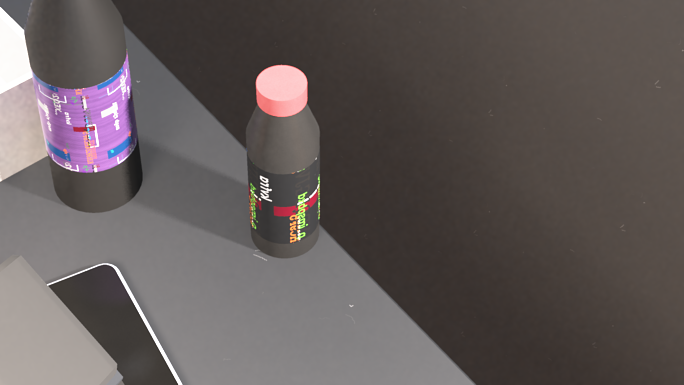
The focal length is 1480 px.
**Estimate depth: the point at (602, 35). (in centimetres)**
Around 110.1 cm

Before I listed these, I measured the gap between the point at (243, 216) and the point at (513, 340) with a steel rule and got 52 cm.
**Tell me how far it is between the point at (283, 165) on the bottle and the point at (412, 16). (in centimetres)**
Around 44.7 cm

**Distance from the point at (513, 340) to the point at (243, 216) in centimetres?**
52 cm

